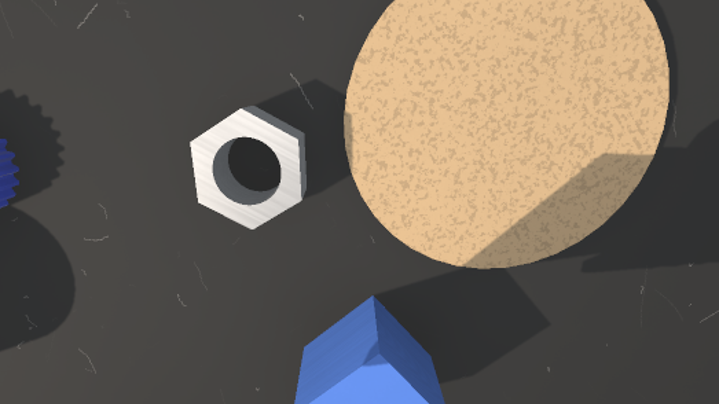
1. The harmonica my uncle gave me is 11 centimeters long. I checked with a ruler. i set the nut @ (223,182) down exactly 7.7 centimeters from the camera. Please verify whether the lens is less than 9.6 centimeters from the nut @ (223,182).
Yes.
